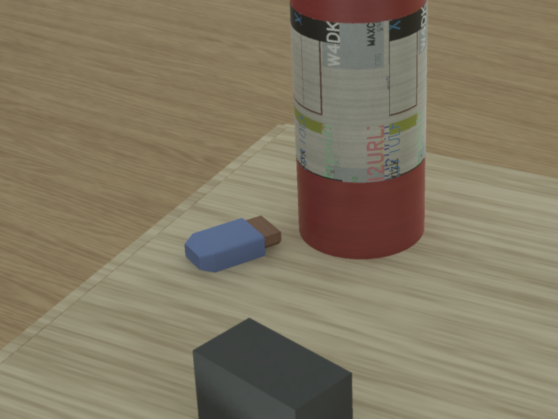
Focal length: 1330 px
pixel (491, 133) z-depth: 323.9 centimetres
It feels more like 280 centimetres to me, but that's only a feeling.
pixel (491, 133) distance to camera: 323.9 centimetres
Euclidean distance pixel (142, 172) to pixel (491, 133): 85.2 centimetres
